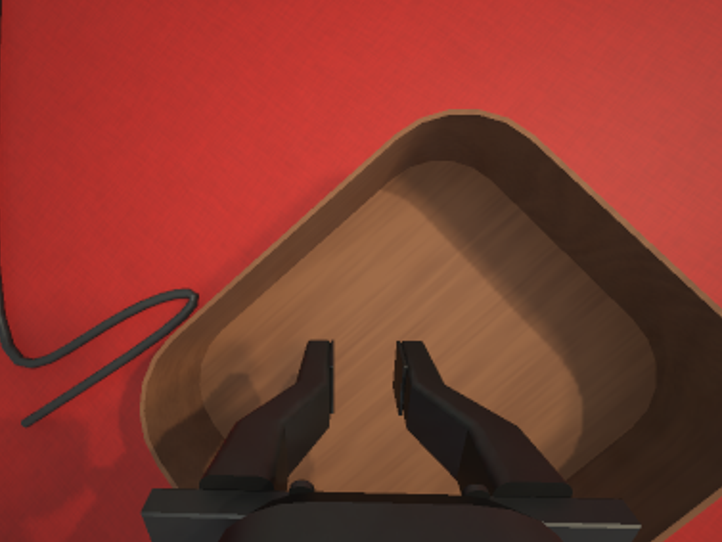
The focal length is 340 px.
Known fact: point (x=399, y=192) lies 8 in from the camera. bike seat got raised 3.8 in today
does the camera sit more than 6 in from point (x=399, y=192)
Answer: yep
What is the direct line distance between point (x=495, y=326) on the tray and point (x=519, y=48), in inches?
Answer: 6
